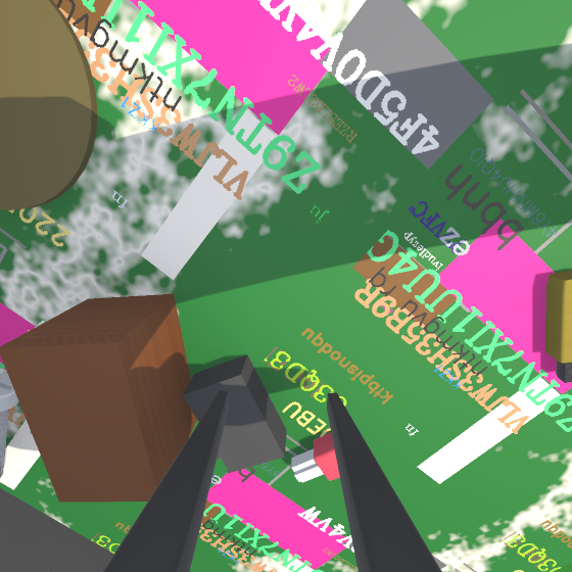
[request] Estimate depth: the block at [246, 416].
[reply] 6 inches.
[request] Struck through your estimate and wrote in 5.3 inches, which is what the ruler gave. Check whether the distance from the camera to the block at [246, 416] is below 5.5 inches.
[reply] Yes.
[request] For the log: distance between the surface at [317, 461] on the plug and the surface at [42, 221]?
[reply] 6.1 inches.
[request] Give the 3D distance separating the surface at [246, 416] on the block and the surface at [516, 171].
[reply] 5.4 inches.
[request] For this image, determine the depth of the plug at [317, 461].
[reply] 5.7 inches.
